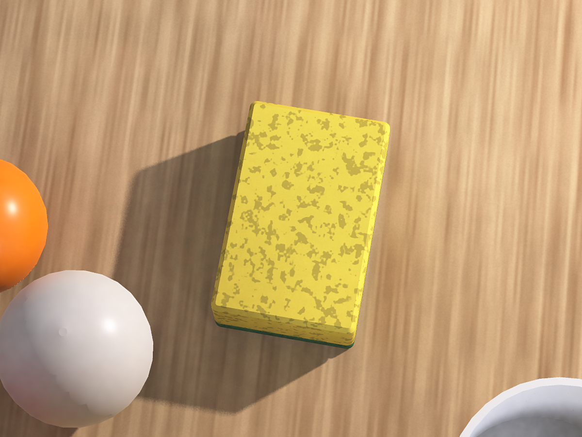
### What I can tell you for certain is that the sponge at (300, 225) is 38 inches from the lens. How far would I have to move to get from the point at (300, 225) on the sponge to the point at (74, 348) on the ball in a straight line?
5.9 inches.

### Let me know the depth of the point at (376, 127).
38.6 inches.

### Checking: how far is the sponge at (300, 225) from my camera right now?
38 inches.

